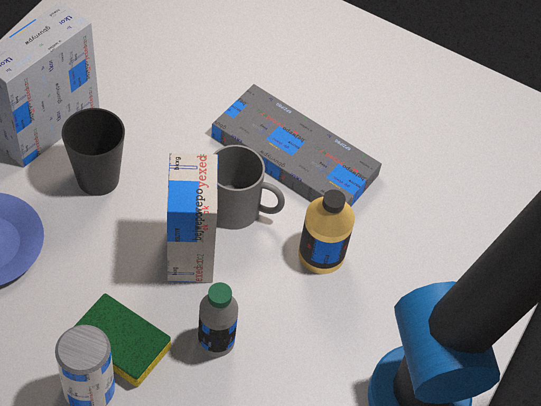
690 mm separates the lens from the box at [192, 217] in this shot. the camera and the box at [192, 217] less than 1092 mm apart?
Yes
